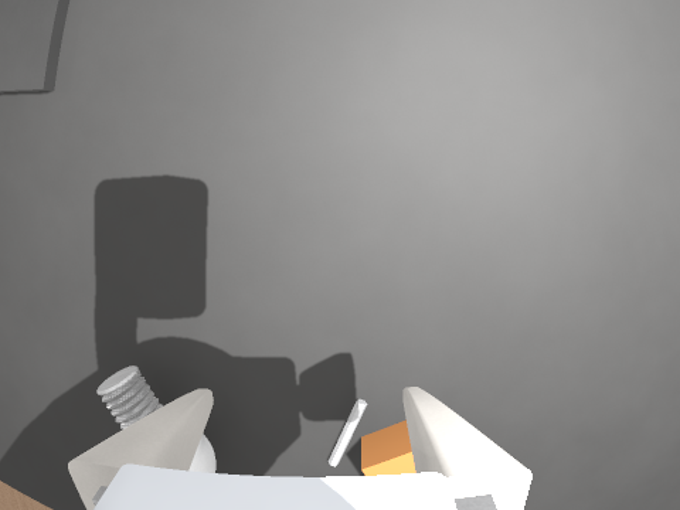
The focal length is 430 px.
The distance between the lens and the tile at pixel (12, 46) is 0.16 metres.
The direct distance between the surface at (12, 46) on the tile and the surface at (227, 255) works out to 0.17 metres.
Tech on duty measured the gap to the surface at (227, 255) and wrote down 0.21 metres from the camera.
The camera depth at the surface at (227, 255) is 0.21 metres.
